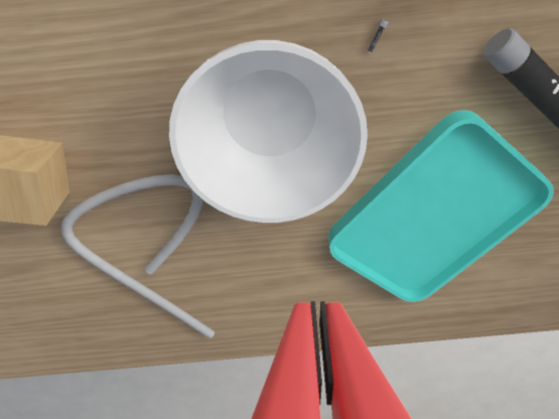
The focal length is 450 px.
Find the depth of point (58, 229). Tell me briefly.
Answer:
Approximately 299 mm.
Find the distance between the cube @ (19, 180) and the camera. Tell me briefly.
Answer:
Around 238 mm.
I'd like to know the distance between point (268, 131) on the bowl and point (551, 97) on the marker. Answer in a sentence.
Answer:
It comes to 151 mm.
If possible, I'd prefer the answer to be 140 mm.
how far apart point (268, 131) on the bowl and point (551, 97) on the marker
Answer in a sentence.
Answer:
It's about 151 mm.
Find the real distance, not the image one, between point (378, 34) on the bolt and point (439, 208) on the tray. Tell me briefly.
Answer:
About 121 mm, straight-line.
